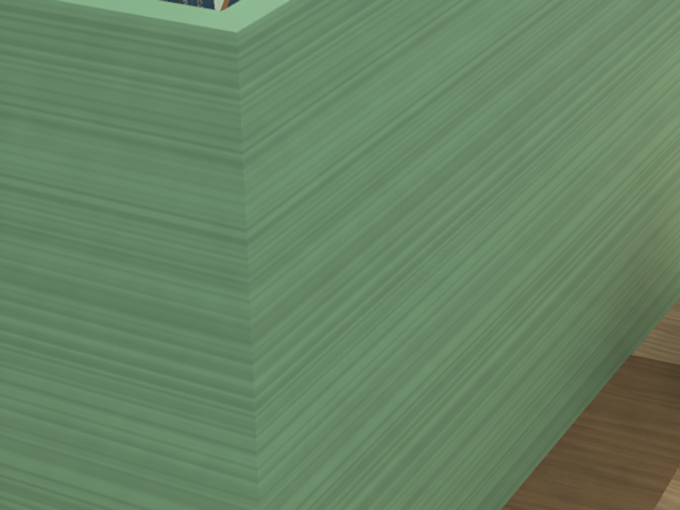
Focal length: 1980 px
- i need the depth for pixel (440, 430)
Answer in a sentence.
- Measured from the camera, pixel (440, 430) is 60.2 cm away.
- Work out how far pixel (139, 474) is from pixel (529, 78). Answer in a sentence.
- The segment joining pixel (139, 474) and pixel (529, 78) has a length of 17.9 cm.
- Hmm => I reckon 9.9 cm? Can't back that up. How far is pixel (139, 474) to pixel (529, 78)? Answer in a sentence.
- A straight line from pixel (139, 474) to pixel (529, 78) would be 17.9 cm long.
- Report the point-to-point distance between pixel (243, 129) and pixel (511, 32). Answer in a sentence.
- Taking depth into account, pixel (243, 129) and pixel (511, 32) are 15.2 cm apart.
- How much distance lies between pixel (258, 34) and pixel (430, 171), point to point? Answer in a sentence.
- The Euclidean distance from pixel (258, 34) to pixel (430, 171) measures 11.3 cm.
